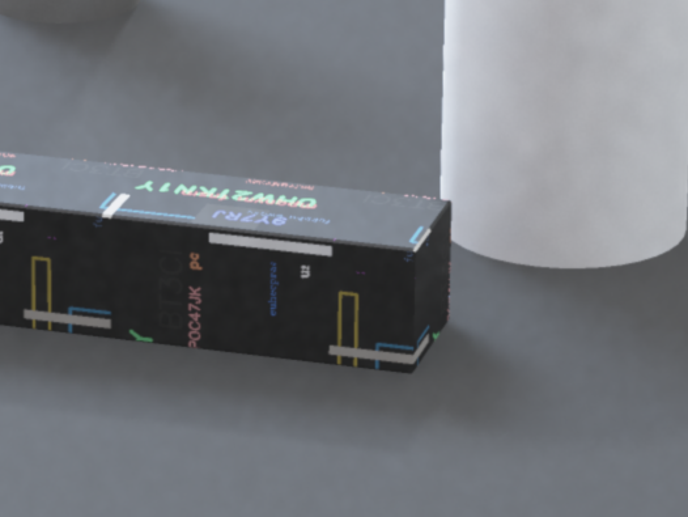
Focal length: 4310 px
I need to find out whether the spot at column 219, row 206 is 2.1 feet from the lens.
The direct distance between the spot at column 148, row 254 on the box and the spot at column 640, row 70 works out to 0.6 feet.
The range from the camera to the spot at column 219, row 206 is 4.3 feet.
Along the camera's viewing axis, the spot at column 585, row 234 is 4.6 feet out.
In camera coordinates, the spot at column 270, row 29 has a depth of 5.3 feet.
